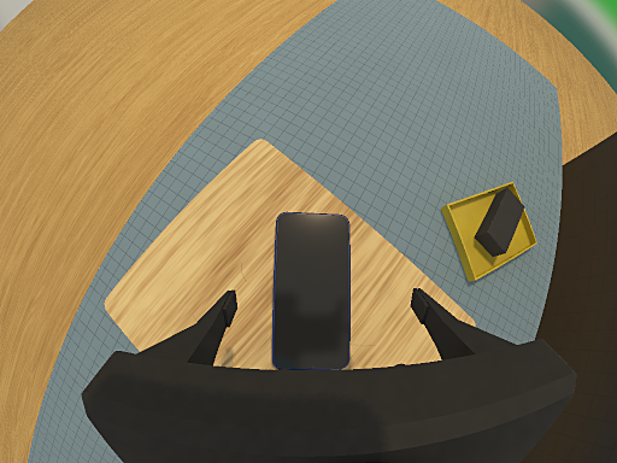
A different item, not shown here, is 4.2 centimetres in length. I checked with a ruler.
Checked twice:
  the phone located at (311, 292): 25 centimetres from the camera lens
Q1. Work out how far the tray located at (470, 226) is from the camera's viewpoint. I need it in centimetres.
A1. 29.2 centimetres.

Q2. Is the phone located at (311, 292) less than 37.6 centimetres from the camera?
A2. Yep.

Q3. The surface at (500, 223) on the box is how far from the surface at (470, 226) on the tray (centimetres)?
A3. 3.7 centimetres.

